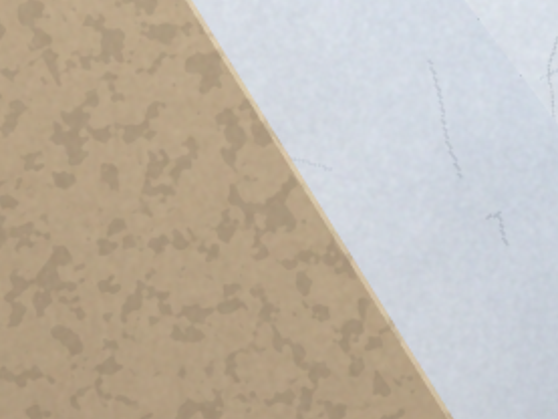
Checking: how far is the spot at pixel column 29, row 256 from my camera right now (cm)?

approximately 18.4 cm

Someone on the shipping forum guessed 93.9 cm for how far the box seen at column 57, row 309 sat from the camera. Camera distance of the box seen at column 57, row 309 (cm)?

approximately 18.4 cm

